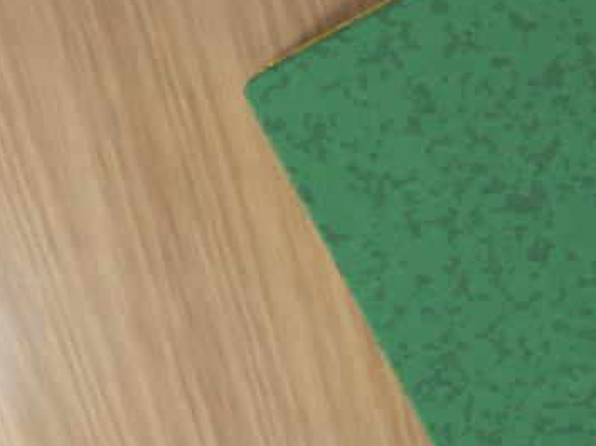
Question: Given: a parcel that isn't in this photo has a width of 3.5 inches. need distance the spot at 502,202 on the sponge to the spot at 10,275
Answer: 4.9 inches

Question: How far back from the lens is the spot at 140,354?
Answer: 7.6 inches

